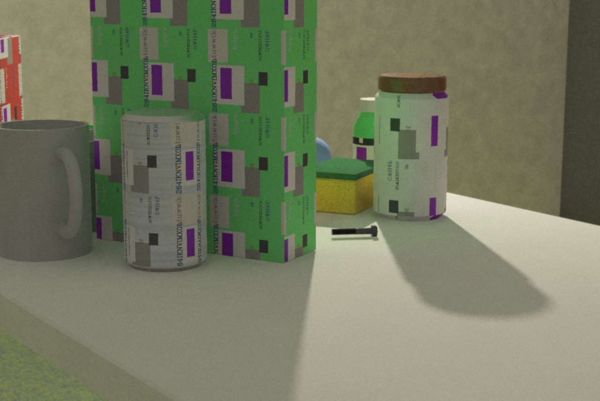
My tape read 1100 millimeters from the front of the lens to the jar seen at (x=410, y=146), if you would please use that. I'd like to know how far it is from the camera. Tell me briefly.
Along the camera's viewing axis, the jar seen at (x=410, y=146) is 1100 millimeters out.
